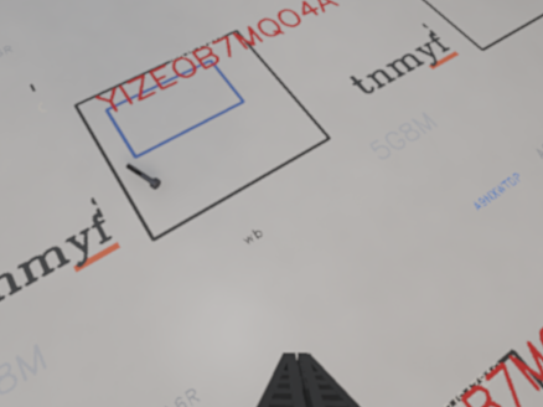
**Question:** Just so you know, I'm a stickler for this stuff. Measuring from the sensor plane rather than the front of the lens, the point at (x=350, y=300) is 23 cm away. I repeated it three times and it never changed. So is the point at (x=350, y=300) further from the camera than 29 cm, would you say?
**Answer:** no

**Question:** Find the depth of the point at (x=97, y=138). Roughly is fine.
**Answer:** 27 cm

